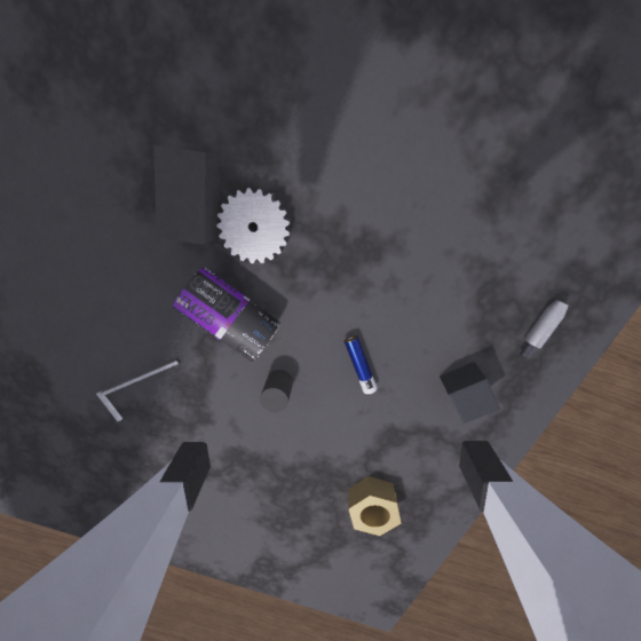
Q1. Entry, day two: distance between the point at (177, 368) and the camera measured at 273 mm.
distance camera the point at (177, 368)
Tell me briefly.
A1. That's 273 mm.

